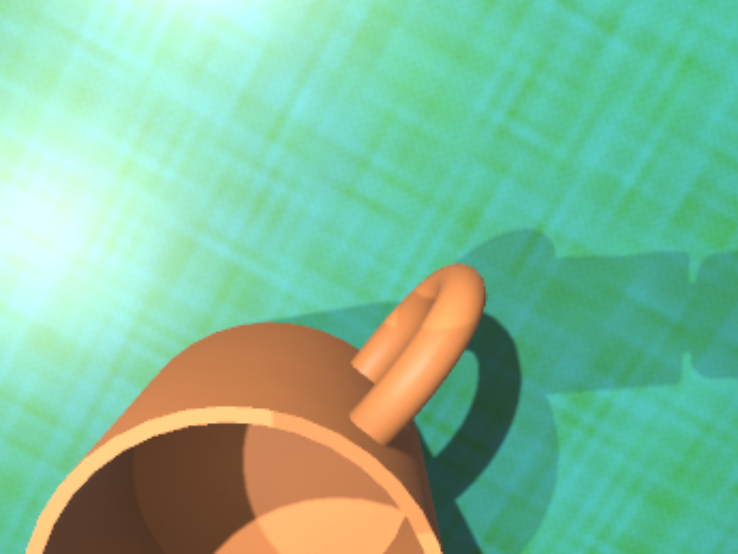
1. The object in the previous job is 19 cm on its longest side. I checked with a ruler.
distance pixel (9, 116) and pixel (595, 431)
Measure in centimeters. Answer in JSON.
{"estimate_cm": 18}
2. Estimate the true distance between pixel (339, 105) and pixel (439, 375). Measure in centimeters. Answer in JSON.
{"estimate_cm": 9}
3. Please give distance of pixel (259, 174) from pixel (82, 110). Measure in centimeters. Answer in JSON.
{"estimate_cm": 5}
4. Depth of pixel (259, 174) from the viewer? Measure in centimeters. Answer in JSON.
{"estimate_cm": 26}
